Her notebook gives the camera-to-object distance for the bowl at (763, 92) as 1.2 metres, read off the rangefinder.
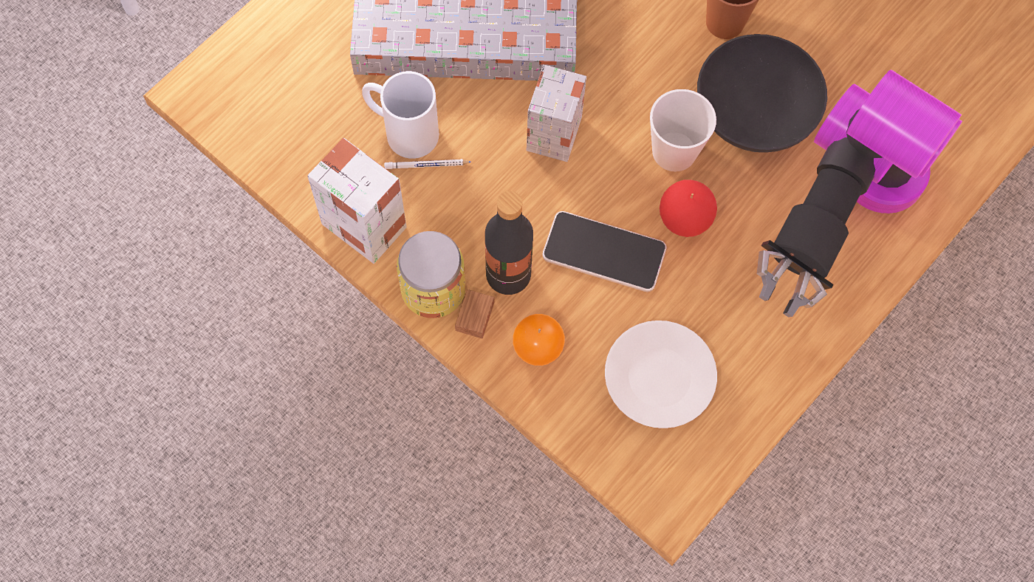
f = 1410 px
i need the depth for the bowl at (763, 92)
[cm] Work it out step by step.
Depth = 120.0 cm (your figure)
So the depth is 120.0 cm.
